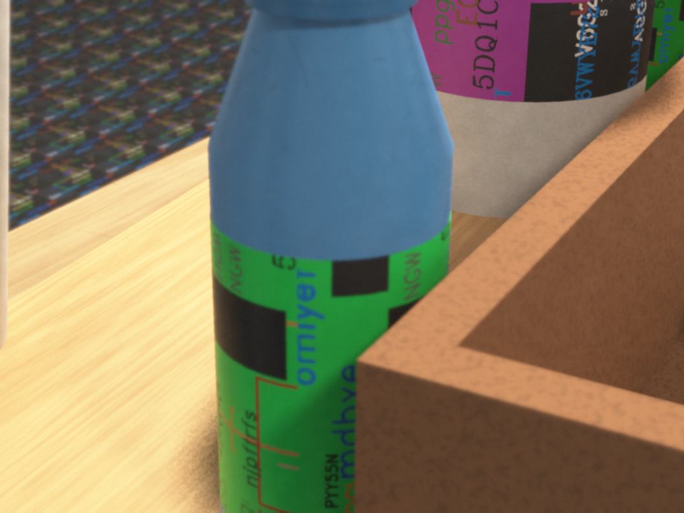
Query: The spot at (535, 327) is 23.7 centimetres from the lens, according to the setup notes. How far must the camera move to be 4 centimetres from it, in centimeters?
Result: 19.7 centimetres
